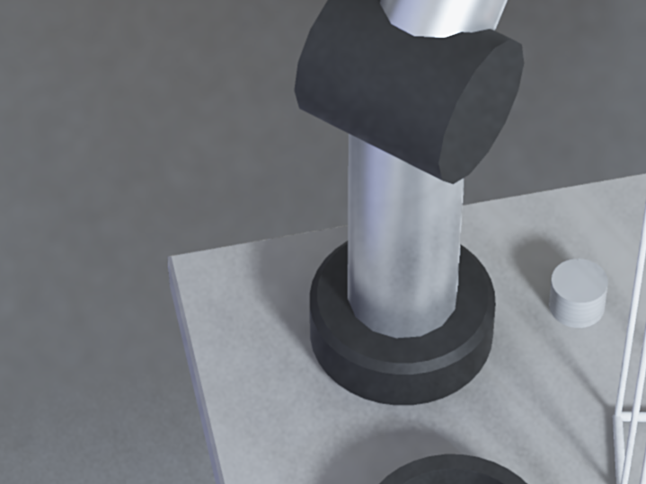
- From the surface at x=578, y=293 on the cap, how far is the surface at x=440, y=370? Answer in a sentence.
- My estimate is 9.2 cm.
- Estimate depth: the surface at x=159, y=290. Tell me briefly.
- 222.1 cm from the camera.
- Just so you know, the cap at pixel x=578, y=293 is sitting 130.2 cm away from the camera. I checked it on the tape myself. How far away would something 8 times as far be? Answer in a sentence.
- It works out to 1041.6 cm.
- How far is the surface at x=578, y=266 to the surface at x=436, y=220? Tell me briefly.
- Straight line: 13.9 cm.
